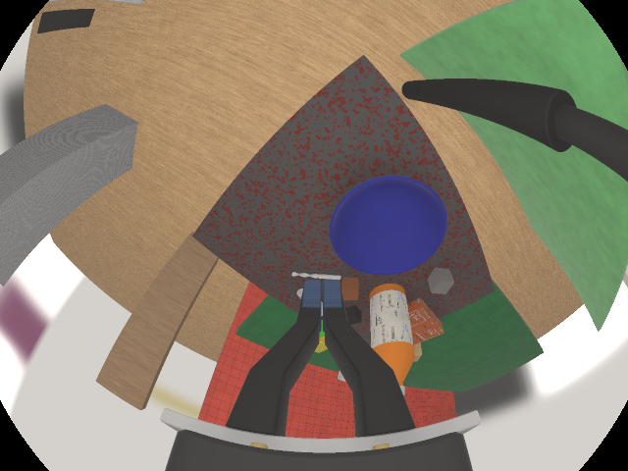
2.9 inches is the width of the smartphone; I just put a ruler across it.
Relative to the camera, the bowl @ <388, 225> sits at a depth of 11 inches.
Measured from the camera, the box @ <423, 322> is 15 inches away.
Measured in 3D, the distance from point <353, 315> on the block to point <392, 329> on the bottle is 4 inches.
